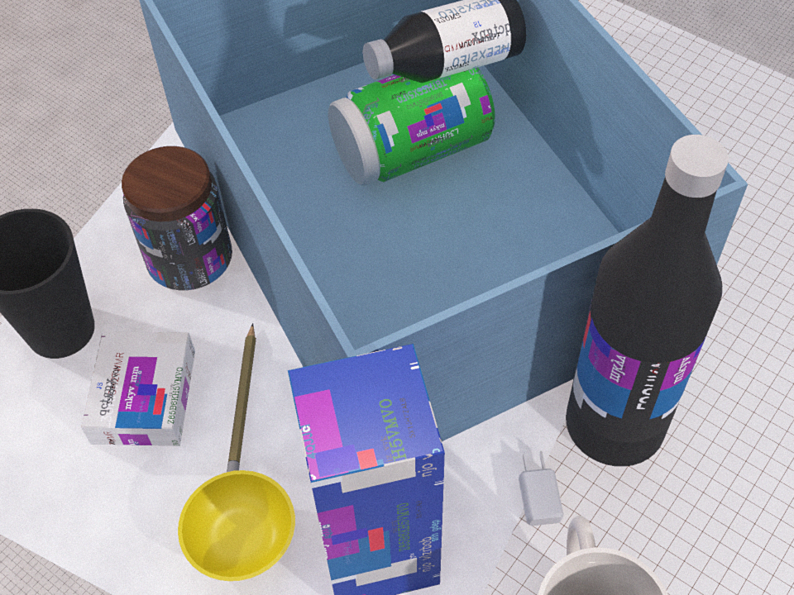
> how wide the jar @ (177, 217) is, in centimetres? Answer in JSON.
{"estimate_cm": 7.2}
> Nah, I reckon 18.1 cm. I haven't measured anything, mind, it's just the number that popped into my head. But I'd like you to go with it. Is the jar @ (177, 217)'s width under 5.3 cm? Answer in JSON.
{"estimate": false}
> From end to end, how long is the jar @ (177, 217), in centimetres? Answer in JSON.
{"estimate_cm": 12}
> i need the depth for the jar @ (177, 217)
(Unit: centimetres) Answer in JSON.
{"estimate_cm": 81.3}
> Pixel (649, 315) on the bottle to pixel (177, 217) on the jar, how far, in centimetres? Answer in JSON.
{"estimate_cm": 37.1}
